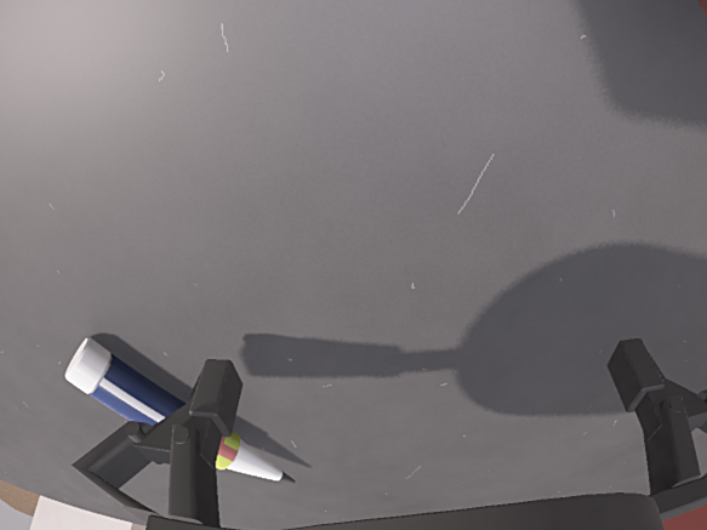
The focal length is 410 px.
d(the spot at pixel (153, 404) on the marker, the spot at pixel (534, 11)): 16 cm
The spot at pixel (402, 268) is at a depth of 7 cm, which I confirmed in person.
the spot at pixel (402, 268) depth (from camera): 7 cm
